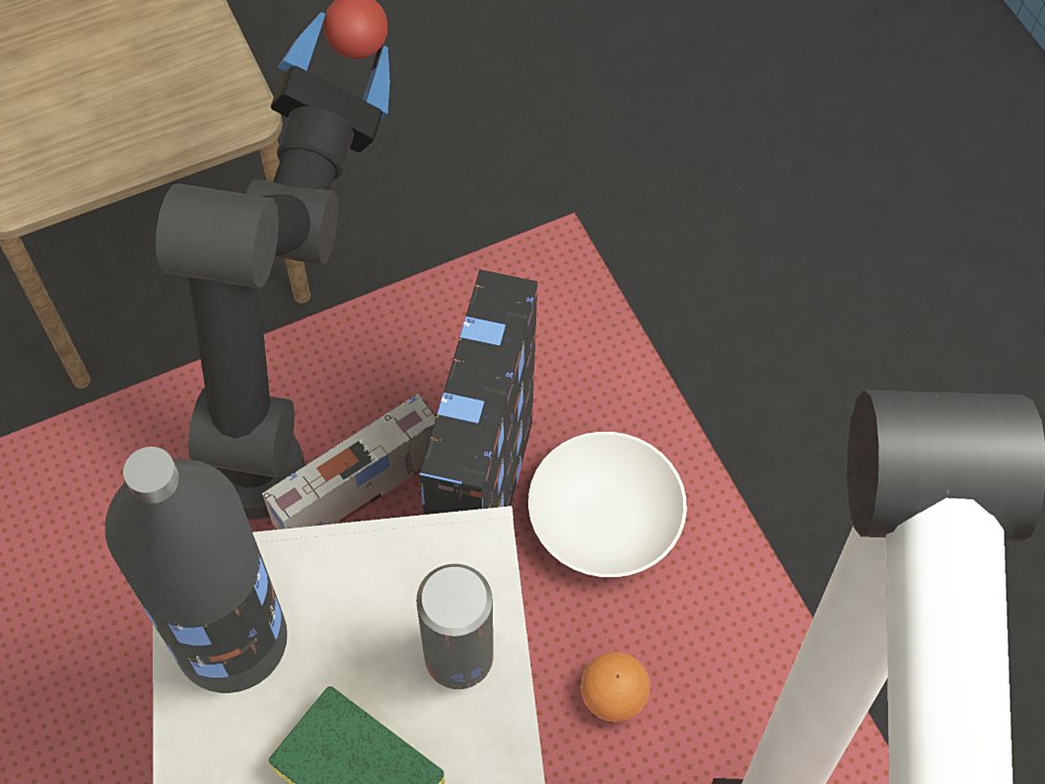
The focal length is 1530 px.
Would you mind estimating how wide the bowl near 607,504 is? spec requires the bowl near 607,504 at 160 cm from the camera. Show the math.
Depth ≈ 151.7 cm
Endpoints: (528, 504), (685, 504)
Size in the image = 685 − 528 = 157 px
Actual size = depth × size in the image ÷ focal length = 151.7 × 157 ÷ 1530 = 15.6 cm
